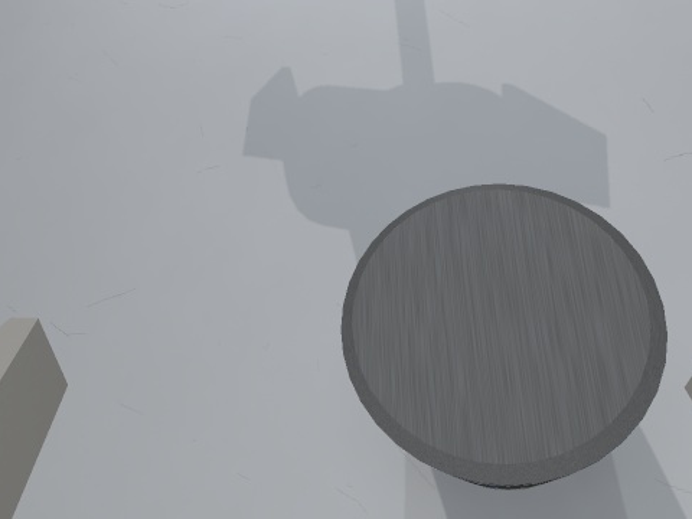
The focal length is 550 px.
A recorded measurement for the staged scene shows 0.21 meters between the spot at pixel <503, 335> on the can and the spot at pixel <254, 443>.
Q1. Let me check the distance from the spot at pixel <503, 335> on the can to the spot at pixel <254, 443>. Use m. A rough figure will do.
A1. 0.21 meters

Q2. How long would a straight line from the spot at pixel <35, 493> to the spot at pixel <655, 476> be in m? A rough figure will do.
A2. 0.37 meters

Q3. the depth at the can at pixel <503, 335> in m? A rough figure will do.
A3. 0.17 meters

